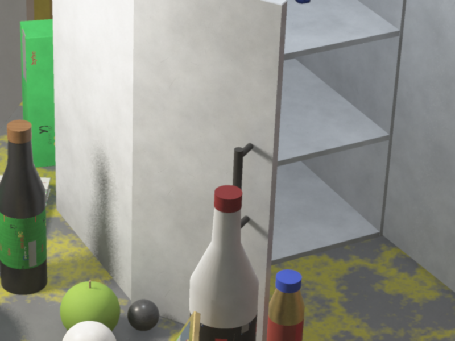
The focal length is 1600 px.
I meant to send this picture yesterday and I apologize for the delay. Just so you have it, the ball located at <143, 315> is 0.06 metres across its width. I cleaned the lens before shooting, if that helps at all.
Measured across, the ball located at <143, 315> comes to 0.06 metres.
